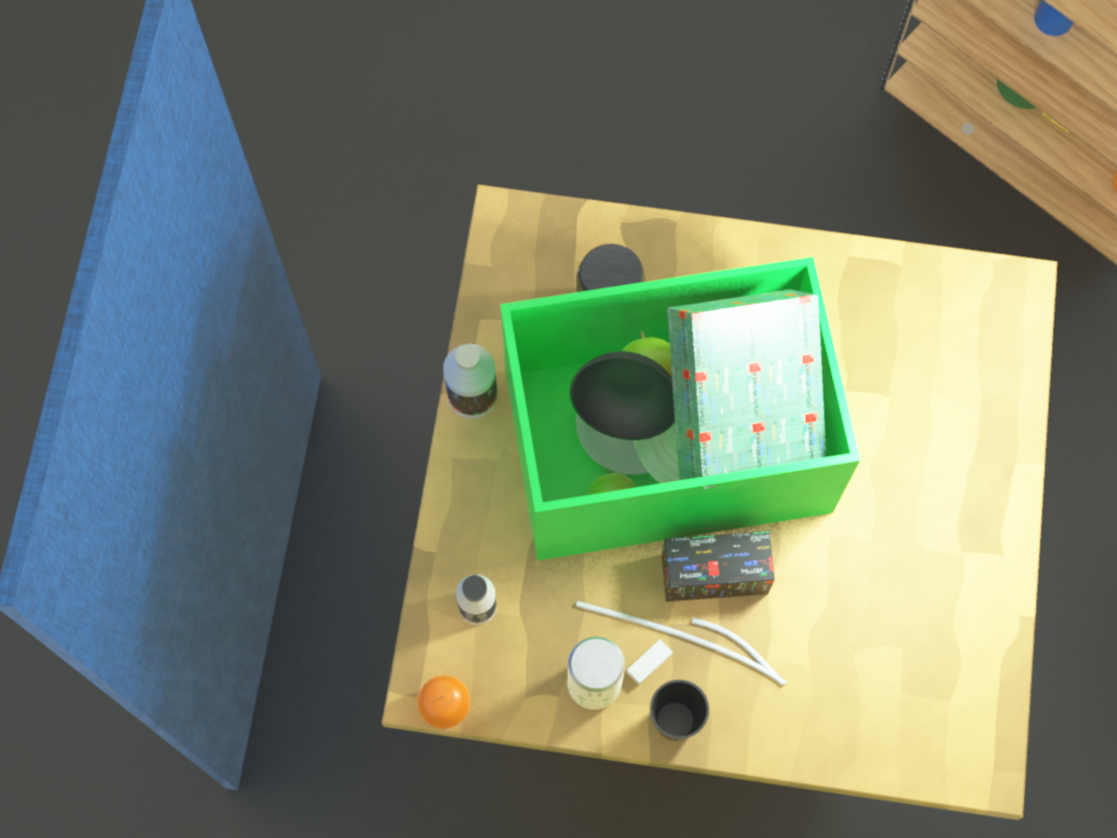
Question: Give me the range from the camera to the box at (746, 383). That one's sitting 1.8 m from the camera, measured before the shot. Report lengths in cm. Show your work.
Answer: Distance ≈ 180.0 cm, as given
So the depth is 180.0 cm.
